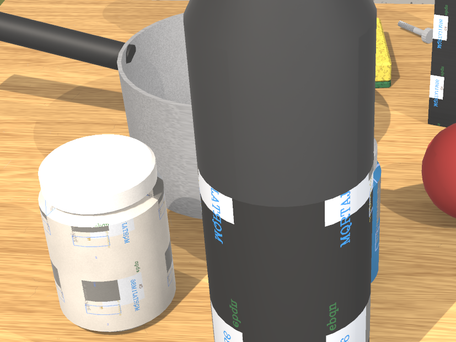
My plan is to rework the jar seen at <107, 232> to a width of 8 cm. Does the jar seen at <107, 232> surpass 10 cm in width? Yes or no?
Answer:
No
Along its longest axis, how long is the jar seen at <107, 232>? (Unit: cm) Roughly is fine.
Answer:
12
